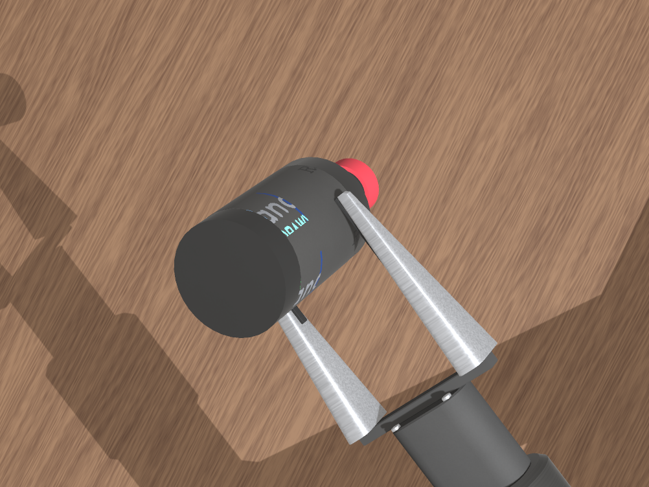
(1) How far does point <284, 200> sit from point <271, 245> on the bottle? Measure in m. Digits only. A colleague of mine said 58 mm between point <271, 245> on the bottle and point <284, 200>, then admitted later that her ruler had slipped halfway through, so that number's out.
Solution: 0.037
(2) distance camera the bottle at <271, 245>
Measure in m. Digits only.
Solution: 0.626
